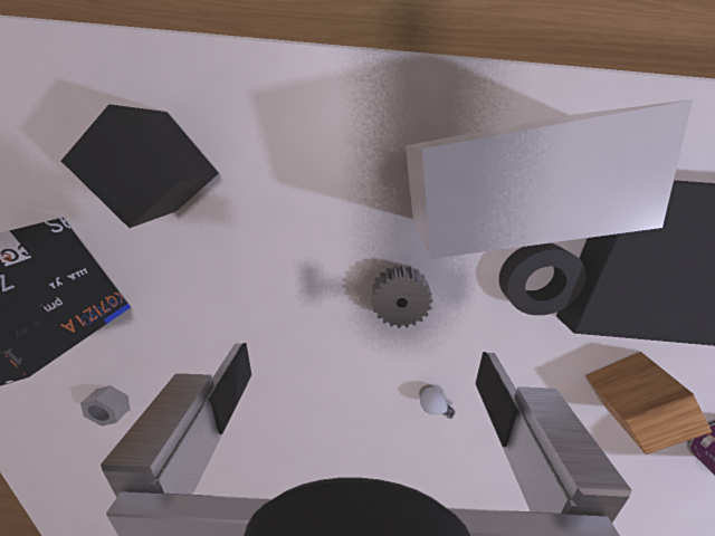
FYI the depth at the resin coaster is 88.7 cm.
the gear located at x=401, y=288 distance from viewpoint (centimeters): 24.5
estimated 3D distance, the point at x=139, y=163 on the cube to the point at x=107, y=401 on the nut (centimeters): 30.2
